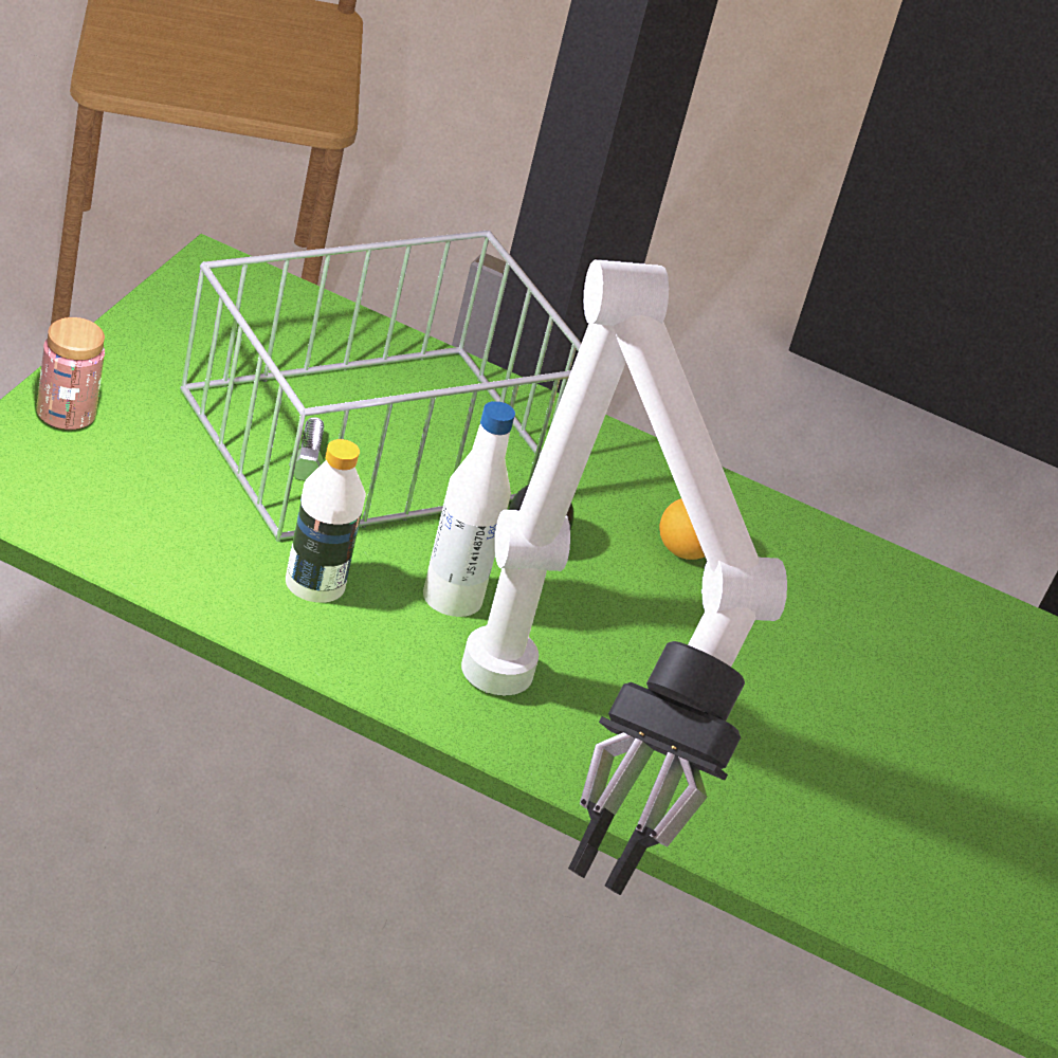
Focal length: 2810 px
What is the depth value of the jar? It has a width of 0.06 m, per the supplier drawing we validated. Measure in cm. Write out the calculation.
Physical size ≈ 6.0 cm (as stated)
Endpoints: (42, 370), (100, 377)
Size in the image = sqrt((100 - 42)^2 + (377 - 370)^2) = 58 px
Distance = focal length * physical size / size in the image = 2810 * 6.0 / 58 = 290.7 cm
